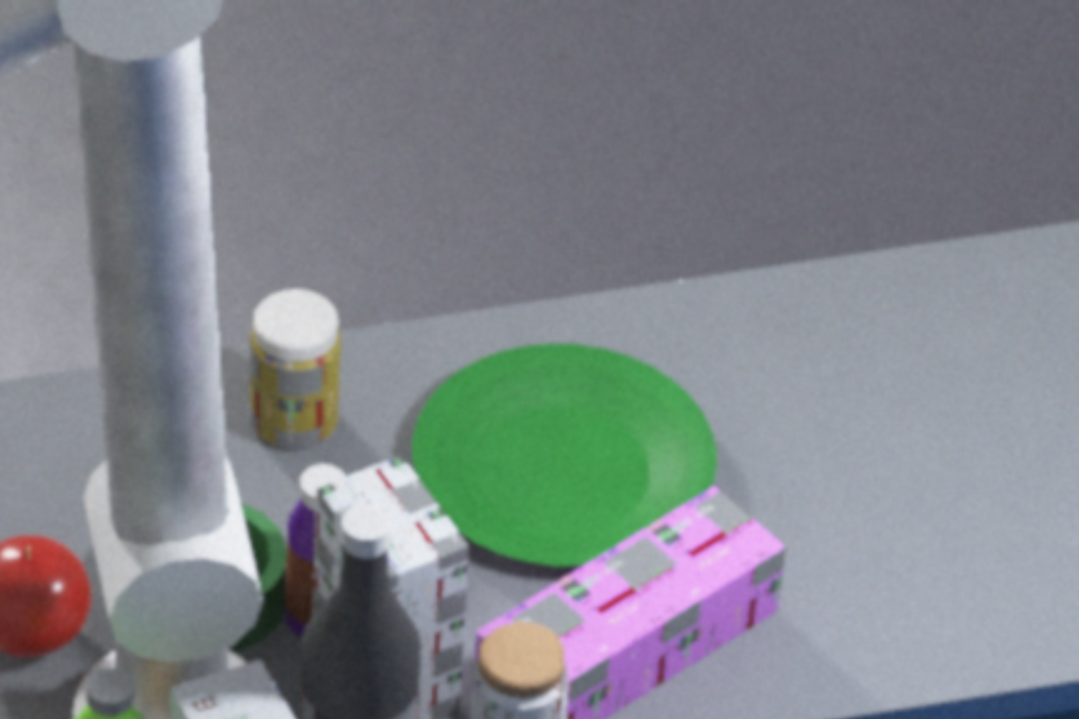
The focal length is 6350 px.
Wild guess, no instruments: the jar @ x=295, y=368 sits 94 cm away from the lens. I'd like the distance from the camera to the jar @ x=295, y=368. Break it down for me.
Real size ≈ 11.0 cm
Edges: (295, 290), (295, 445)
Apparent size = 445 − 290 = 155 px
Distance from the camera = focal length × real size / apparent size = 6350 × 11.0 / 155 = 450.6 cm
